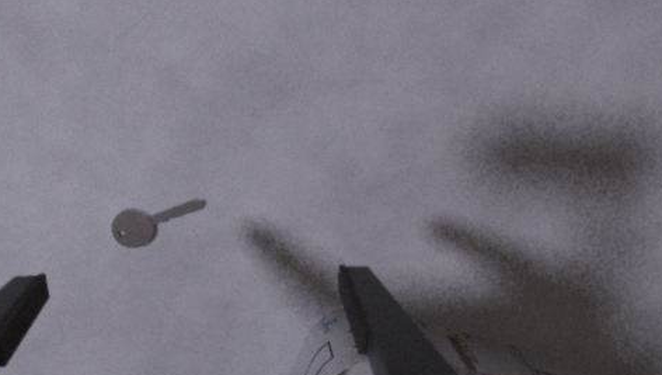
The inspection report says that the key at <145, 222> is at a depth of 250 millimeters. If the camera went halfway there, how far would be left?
125 millimeters

